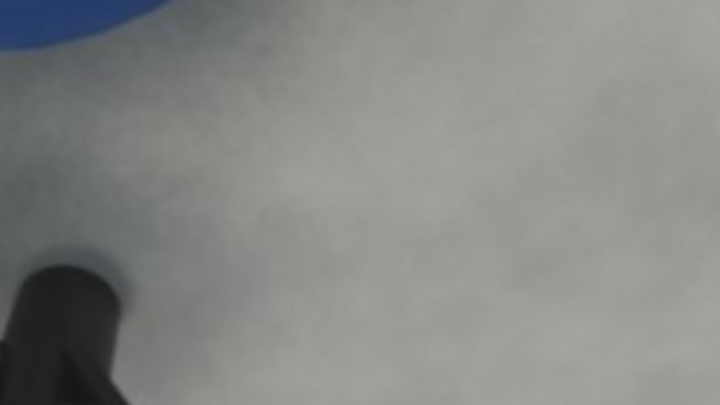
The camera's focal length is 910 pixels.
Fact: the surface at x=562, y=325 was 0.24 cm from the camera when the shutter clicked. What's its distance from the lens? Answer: I think there's been a mix-up: it looks like 0.24m, not 0.24 cm.
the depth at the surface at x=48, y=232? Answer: 0.21m
